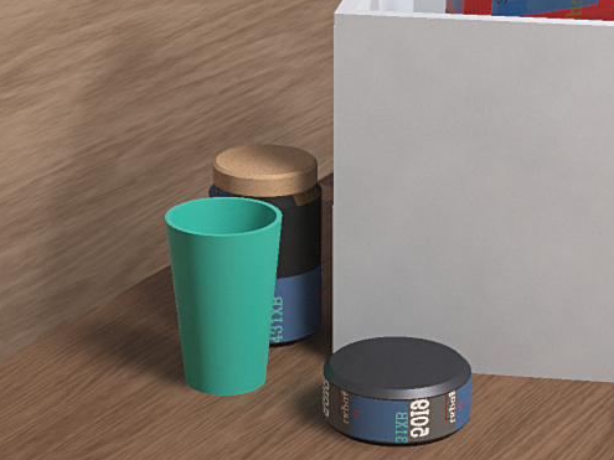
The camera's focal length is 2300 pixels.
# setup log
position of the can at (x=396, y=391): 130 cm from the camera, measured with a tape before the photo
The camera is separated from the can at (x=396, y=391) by 130 cm.
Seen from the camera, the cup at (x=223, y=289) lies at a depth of 135 cm.
